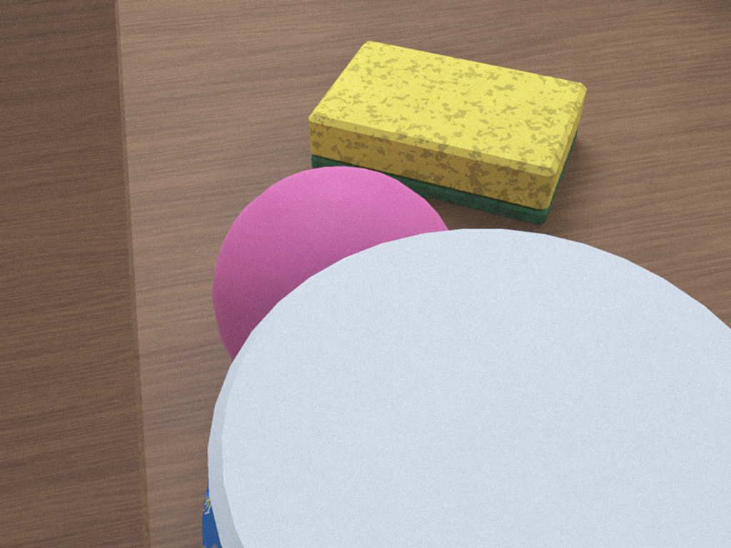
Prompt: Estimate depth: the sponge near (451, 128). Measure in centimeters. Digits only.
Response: 28.9

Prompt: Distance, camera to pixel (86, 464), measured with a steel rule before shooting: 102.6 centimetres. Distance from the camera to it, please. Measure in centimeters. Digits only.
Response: 102.6

